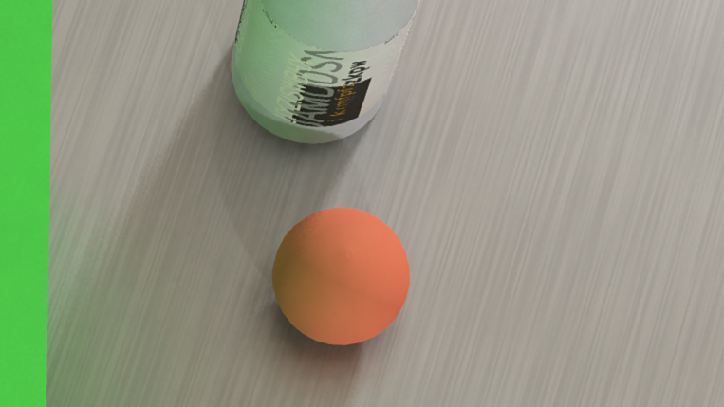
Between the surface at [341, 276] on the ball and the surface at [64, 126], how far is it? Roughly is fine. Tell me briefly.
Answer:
10 cm
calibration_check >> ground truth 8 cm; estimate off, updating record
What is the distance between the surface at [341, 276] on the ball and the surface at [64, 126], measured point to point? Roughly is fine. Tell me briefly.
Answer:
8 cm
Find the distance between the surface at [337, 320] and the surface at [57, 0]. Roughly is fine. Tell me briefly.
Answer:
Straight line: 11 cm.
